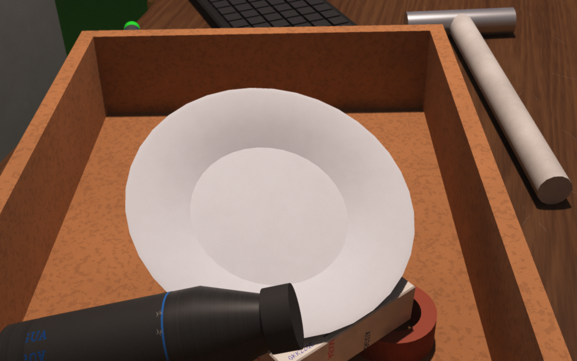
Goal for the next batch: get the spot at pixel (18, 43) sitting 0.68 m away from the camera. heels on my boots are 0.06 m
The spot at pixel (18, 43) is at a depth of 1.16 m.
